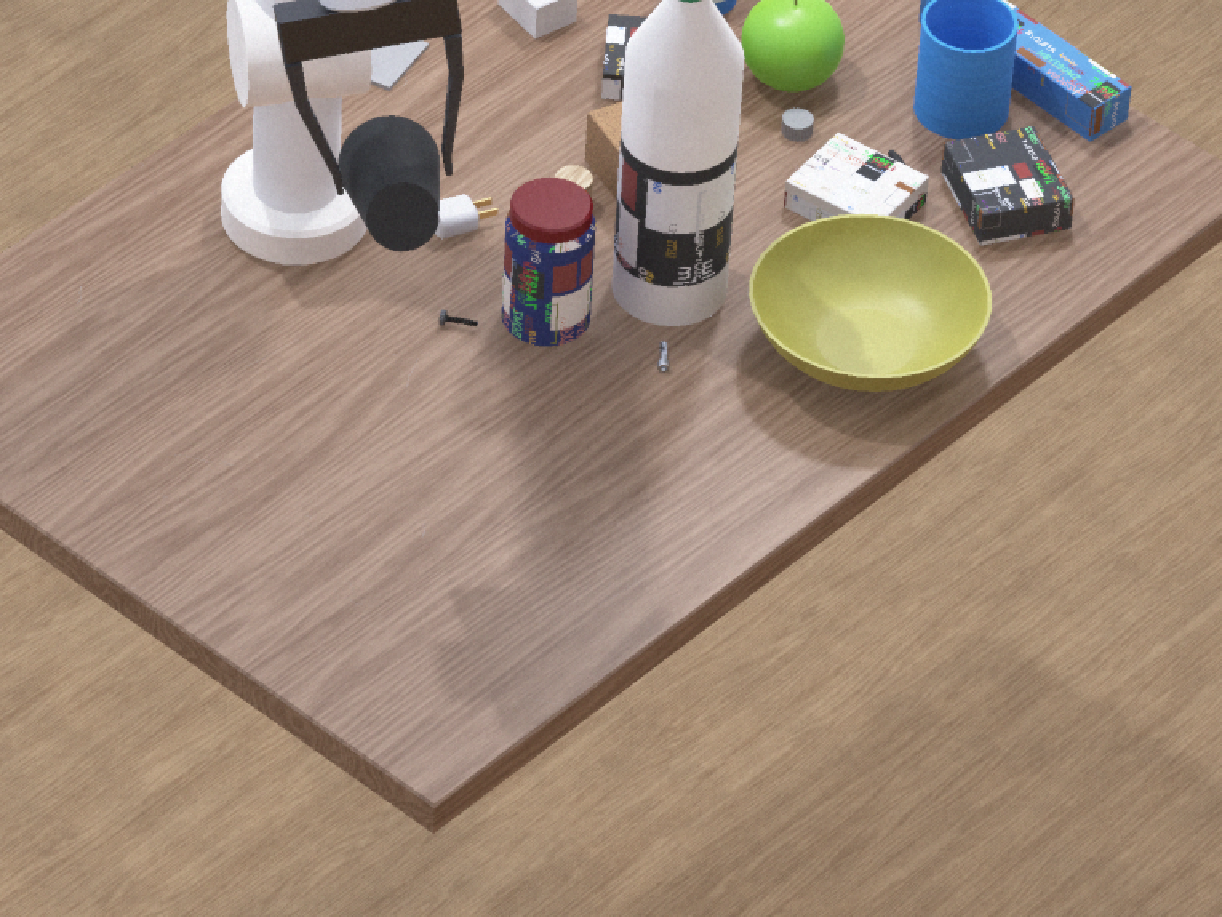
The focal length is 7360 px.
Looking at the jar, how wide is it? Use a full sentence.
The jar measures 0.07 m across.
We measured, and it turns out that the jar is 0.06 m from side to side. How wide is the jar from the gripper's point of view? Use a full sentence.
Edge to edge, the jar spans 0.06 m.
